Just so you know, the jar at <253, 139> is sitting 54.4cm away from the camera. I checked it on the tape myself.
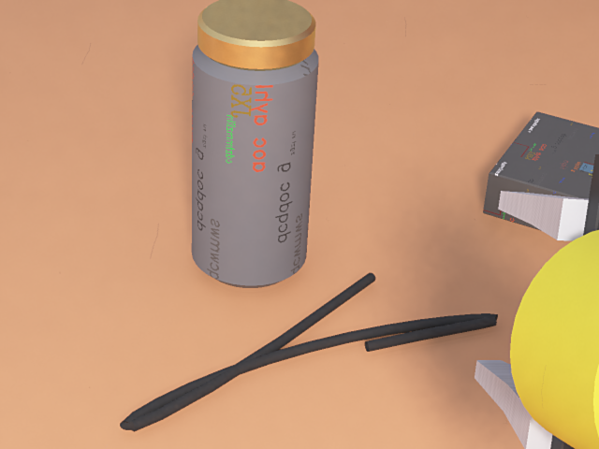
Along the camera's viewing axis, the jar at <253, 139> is 54.4cm out.
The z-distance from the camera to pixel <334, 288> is 59.7cm.
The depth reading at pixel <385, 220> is 64.8cm.
